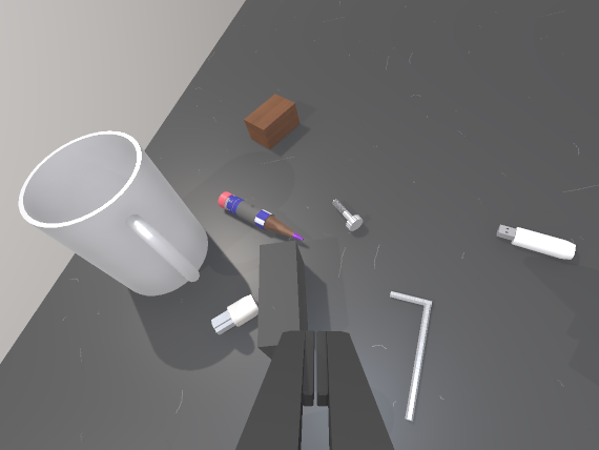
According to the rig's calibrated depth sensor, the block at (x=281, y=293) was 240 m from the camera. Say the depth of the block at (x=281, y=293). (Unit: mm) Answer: 240 m can't be right. It looks like about 237 mm.
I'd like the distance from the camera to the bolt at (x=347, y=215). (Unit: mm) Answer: 298 mm
